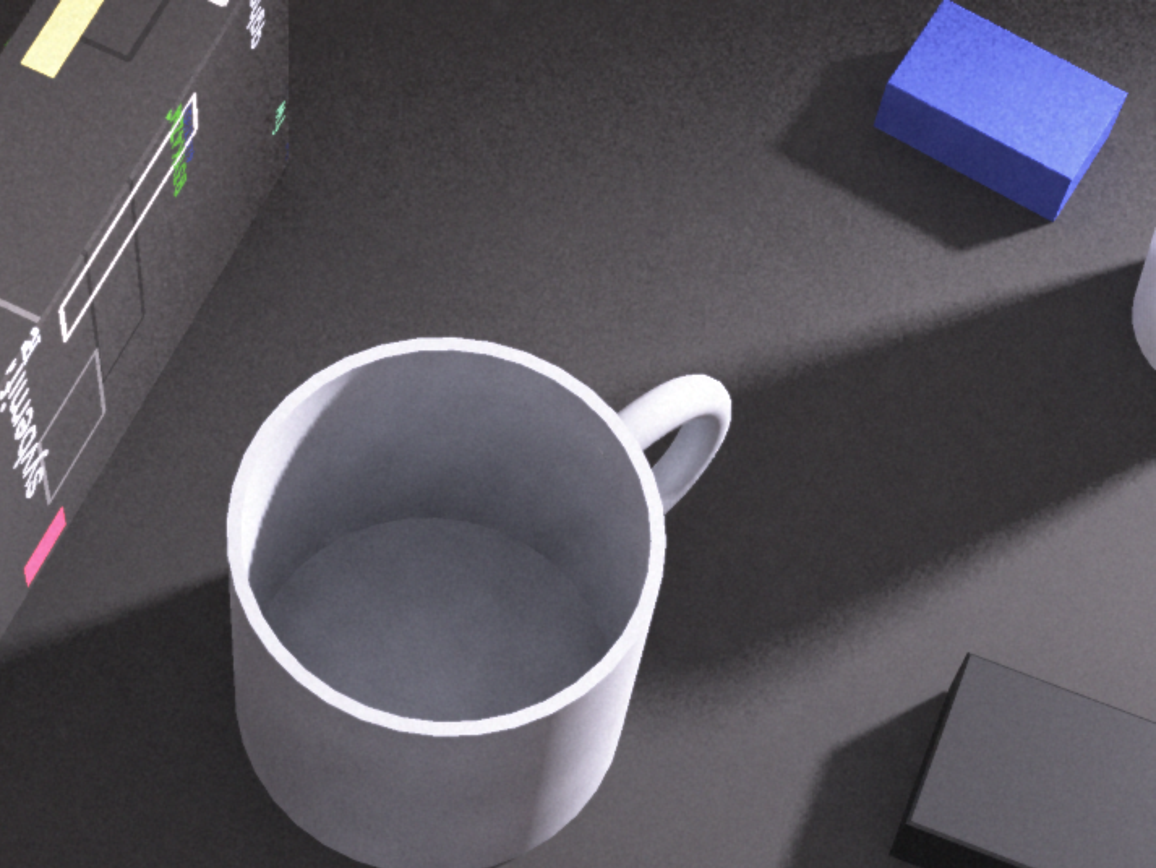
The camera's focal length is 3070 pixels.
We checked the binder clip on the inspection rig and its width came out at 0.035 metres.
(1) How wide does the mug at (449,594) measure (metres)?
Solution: 0.091 meters.
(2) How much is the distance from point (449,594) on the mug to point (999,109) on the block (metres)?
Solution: 0.187 meters.
